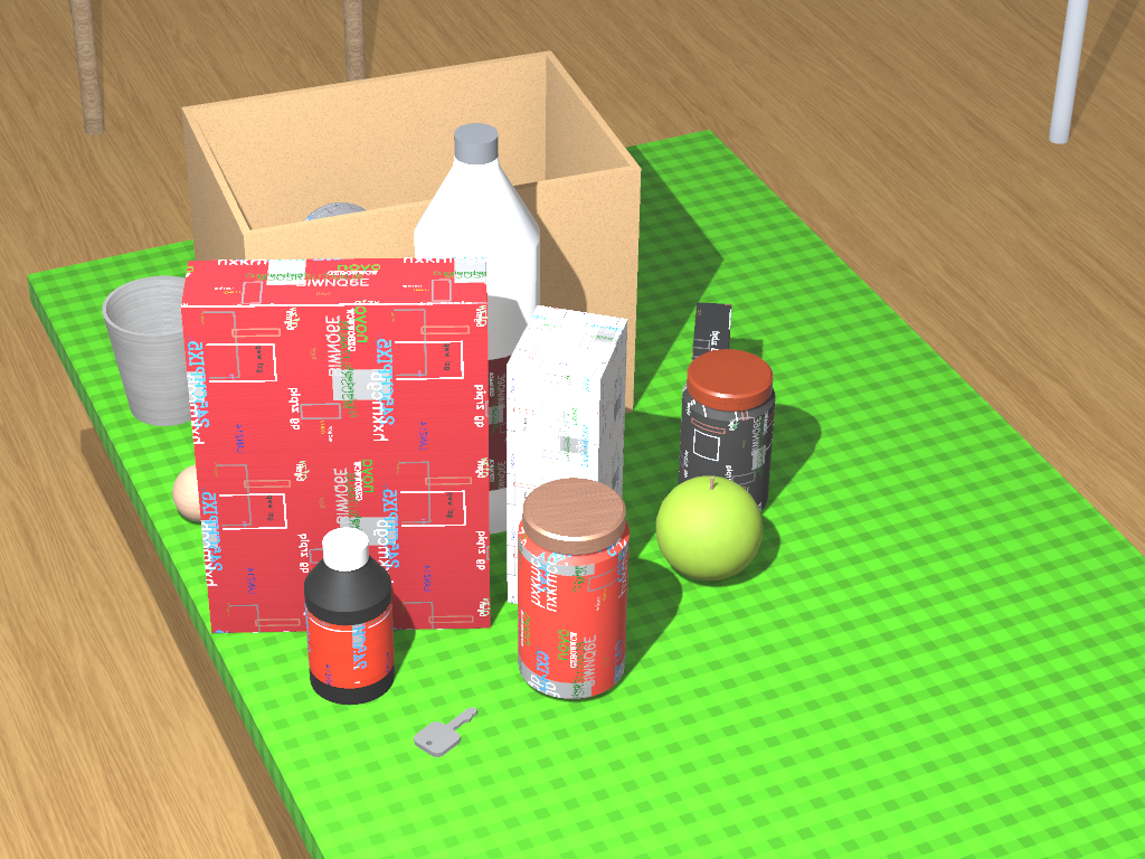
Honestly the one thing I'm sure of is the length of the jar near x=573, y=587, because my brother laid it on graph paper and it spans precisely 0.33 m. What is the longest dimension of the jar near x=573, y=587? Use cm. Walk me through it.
Real size ≈ 33.0 cm (given)
So the length is 33.0 cm.
